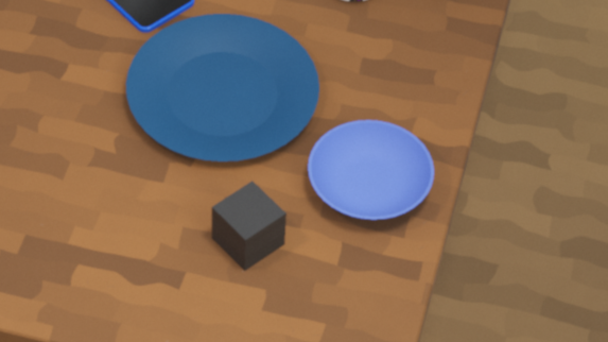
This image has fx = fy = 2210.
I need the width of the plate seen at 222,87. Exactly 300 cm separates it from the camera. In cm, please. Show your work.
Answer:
Distance = 300.0 cm (from the question)
Edges: (126, 87), (318, 87)
Span in the image = 318 - 126 = 192 px
True span = distance × span in the image / focal length = 300.0 × 192 / 2210 = 26.1 cm
